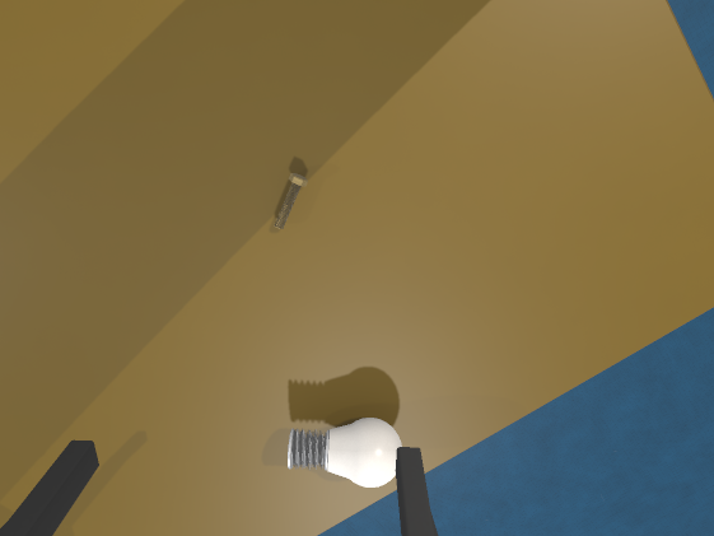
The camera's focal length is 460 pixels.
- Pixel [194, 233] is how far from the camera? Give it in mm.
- about 280mm
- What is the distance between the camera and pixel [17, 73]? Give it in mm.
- about 247mm
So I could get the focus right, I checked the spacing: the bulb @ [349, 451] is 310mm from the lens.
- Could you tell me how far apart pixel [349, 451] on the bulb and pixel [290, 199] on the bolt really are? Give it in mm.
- about 170mm
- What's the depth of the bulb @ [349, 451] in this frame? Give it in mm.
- 310mm
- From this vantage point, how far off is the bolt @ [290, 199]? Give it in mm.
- about 278mm
